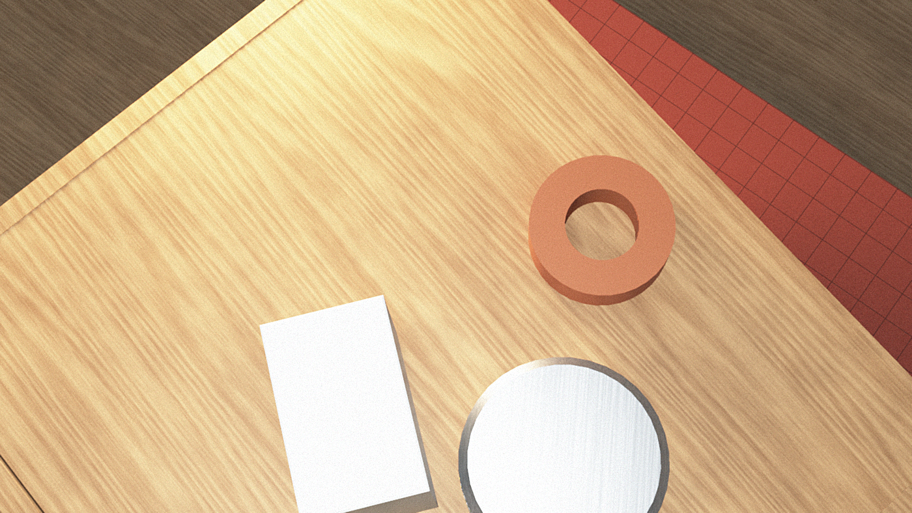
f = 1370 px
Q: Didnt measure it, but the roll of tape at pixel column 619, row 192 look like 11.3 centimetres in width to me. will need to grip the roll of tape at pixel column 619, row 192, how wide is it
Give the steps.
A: Distance ≈ 58.7 cm
Opposite edges: (528, 230), (675, 230)
Size in pixels = 675 - 528 = 147 px
True size = distance · size in pixels / focal length = 58.7 · 147 / 1370 = 6.3 cm
